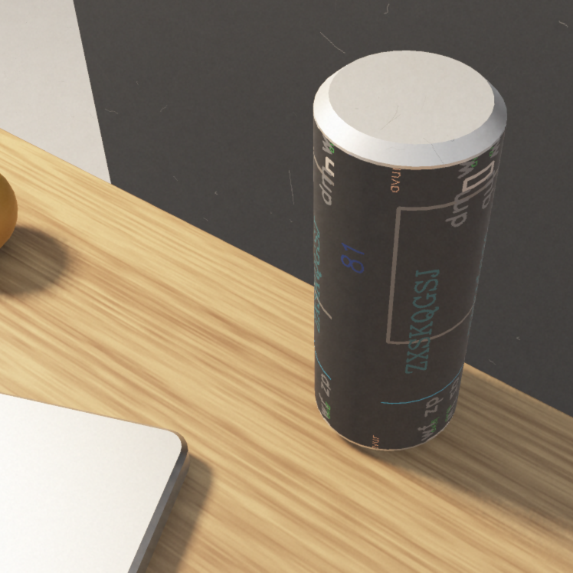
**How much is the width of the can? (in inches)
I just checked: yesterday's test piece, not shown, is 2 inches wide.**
2 inches.

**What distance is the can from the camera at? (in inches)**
10 inches.

